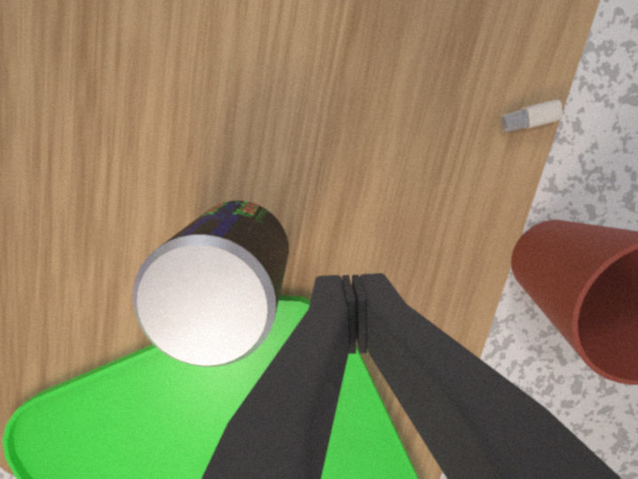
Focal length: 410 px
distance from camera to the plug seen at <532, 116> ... 11 in
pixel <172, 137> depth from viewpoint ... 12 in
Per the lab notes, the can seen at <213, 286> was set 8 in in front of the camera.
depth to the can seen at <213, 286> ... 8 in
